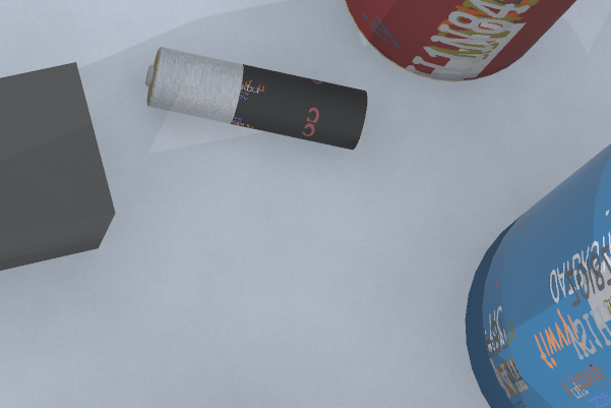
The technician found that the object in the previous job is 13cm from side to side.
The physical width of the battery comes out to 1.4cm.
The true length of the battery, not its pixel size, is 5.1cm.
